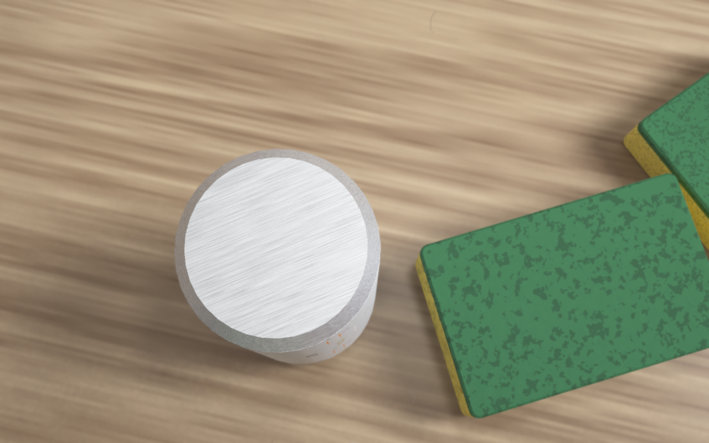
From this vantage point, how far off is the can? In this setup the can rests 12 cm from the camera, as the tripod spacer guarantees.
12 cm

